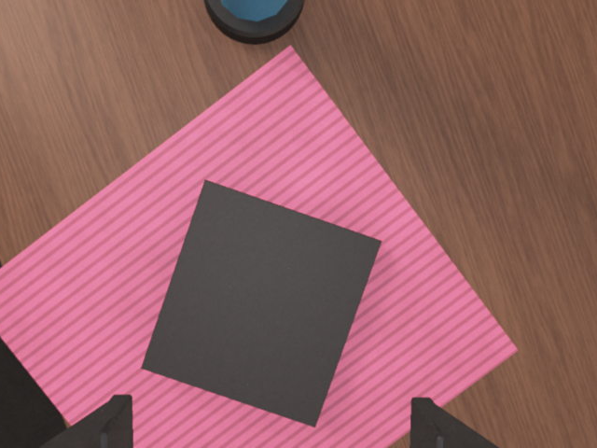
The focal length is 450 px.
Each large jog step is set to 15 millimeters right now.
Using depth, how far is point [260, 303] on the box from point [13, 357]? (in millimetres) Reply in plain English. Just about 695 millimeters.
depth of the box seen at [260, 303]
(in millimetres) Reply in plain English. Roughly 375 millimeters from the viewpoint.
